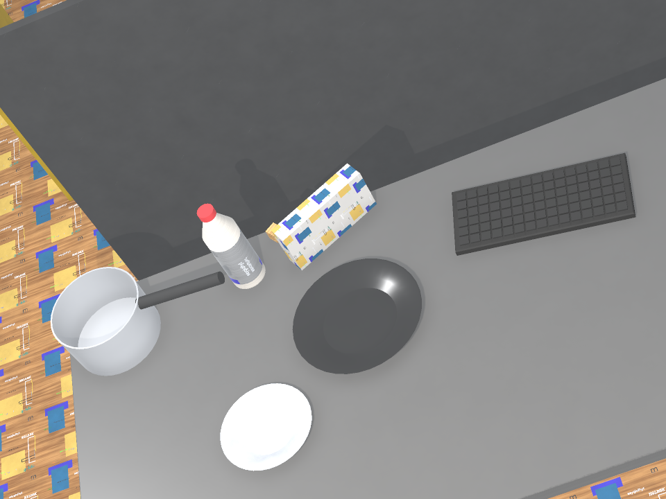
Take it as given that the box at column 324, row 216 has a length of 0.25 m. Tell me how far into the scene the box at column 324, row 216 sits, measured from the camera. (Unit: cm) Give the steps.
Real span ~ 25.0 cm (your figure)
Edges: (284, 251), (364, 181)
Span in pixels = sqrt((364 - 284)**2 + (251 - 181)**2) = 106 px
Focal length ~ 1490 px
Depth = focal length * real span / span in pixels = 1490 * 25.0 / 106 = 351.4 cm
